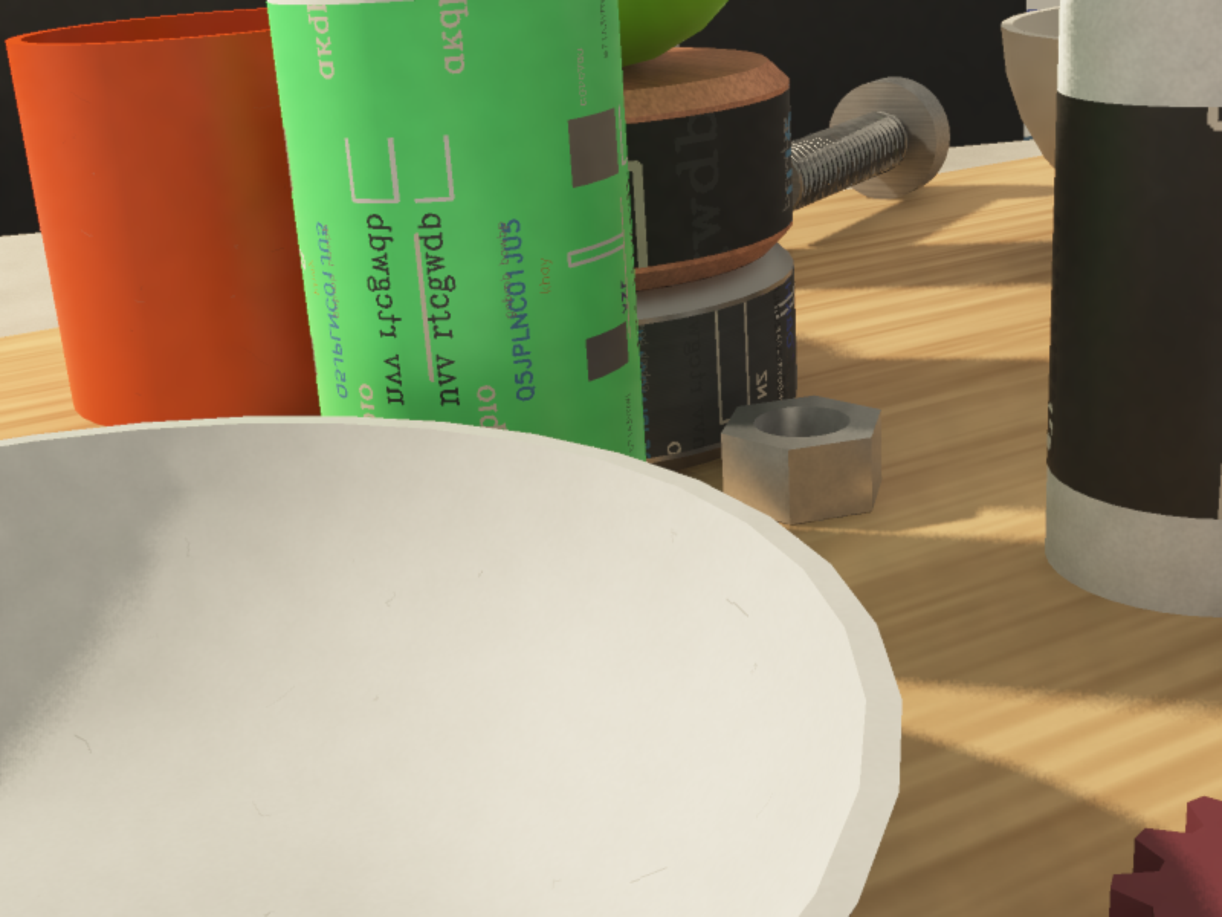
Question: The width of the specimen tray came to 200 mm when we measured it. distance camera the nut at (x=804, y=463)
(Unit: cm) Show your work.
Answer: Real size ≈ 2.7 cm
Opposite edges: (723, 460), (880, 460)
Apparent size = 880 - 723 = 157 px
Focal length ≈ 1610 px
Distance from the camera = focal length · real size / apparent size = 1610 · 2.7 / 157 = 27.7 cm
